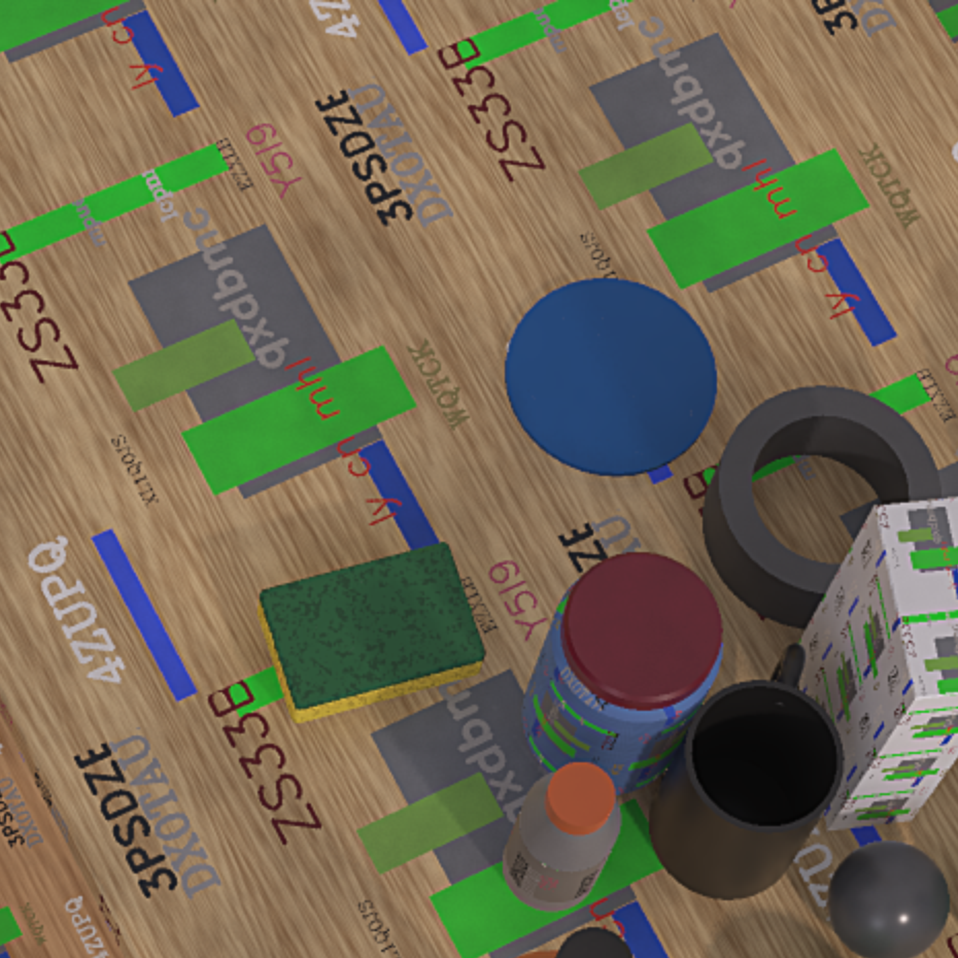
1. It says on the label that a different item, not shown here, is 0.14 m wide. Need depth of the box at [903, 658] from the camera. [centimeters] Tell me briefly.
Depth: 165 centimetres.
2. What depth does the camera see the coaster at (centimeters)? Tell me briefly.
188 centimetres.
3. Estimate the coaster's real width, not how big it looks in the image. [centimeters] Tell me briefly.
Around 10 centimetres, I'd say.
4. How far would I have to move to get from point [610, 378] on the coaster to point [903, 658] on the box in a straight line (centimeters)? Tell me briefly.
Around 29 centimetres.
